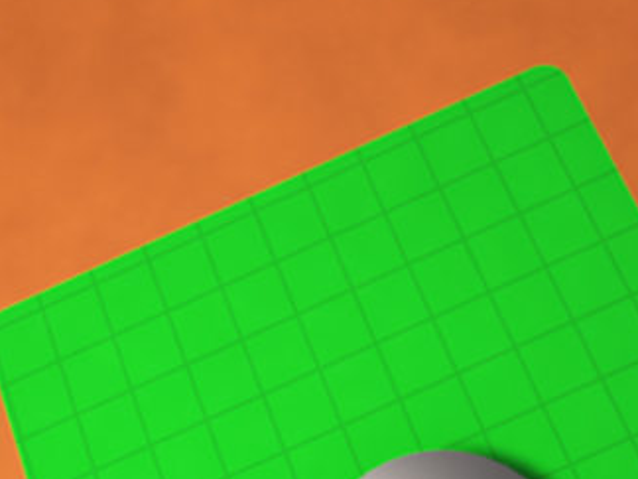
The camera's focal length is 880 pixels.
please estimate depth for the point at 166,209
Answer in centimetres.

Approximately 46 cm

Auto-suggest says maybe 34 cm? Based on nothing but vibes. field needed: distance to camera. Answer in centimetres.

Approximately 46 cm

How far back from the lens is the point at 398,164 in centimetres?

Approximately 43.8 cm

